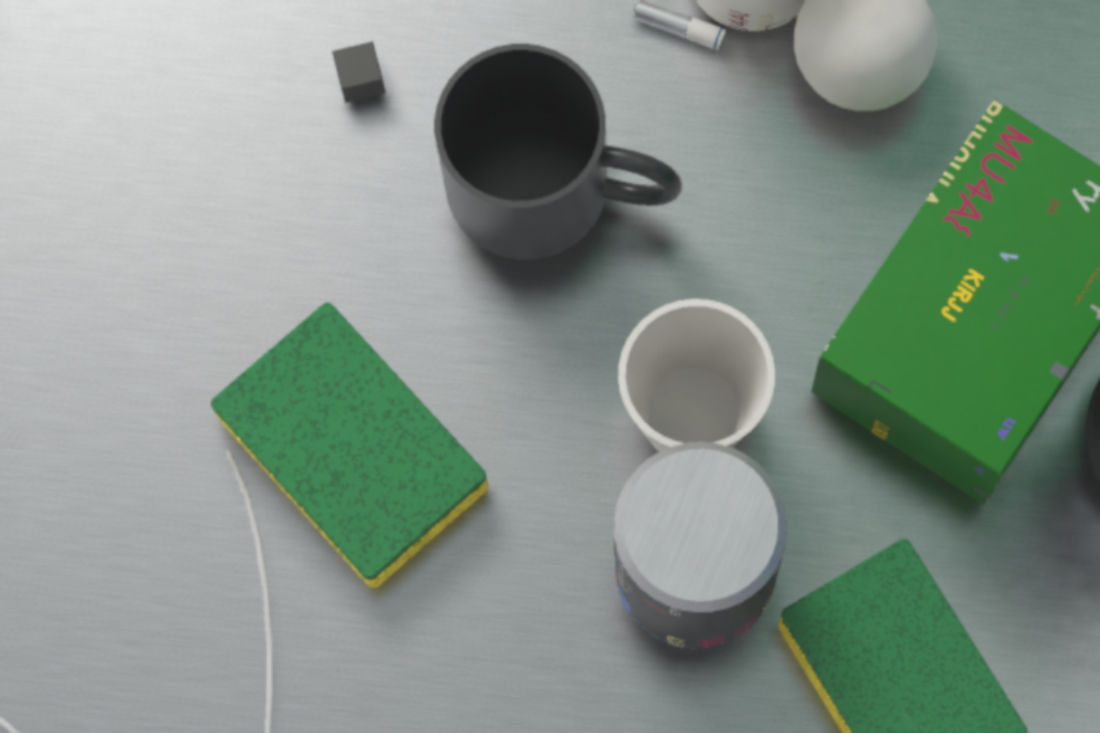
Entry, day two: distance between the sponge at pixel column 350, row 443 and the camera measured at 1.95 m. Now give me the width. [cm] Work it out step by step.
Depth = 195.0 cm, as given
Edge pixels: (289, 498), (409, 390)
Span in pixels = sqrt((409 - 289)**2 + (498 - 390)**2) = 161 px
Focal length ~ 3190 px
Physical span = depth * span in pixels / focal length = 195.0 * 161 / 3190 = 9.8 cm
